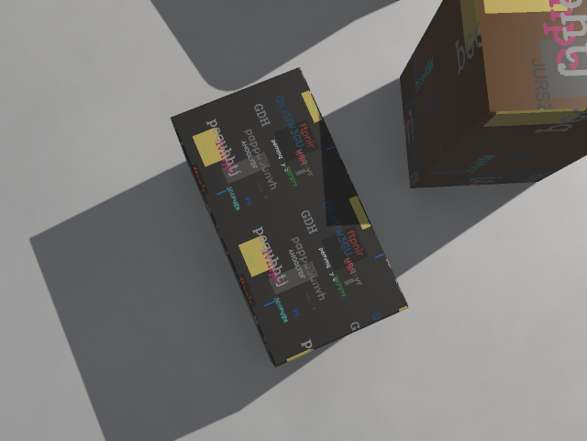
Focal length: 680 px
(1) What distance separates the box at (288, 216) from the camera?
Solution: 30.6 centimetres
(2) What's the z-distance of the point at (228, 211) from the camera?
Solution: 30.5 centimetres
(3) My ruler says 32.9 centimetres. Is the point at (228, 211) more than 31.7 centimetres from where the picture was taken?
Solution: yep
